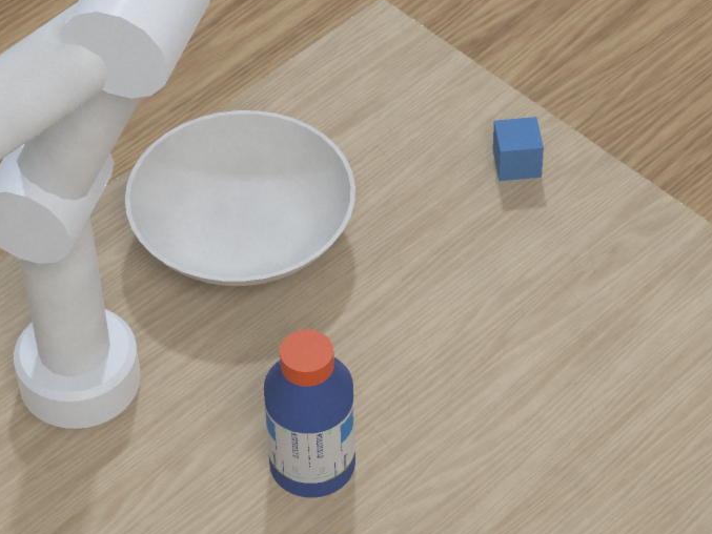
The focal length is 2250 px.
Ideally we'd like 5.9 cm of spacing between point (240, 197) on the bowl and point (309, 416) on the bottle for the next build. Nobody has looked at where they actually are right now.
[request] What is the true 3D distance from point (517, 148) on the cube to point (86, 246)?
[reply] approx. 32.7 cm
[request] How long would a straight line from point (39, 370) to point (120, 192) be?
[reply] approx. 18 cm
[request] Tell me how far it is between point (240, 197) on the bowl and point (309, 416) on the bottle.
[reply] approx. 24.8 cm
